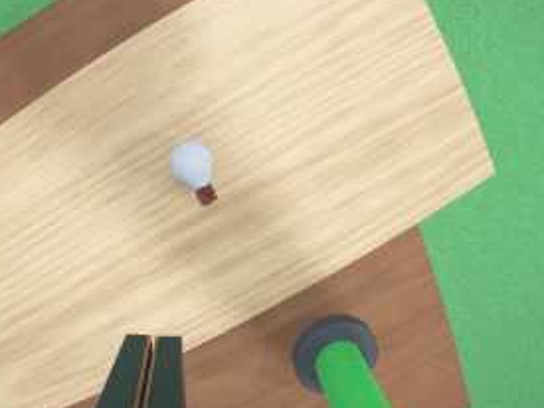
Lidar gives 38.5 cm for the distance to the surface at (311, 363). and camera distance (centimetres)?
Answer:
38.5 cm
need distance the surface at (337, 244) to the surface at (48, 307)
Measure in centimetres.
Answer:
24.1 cm
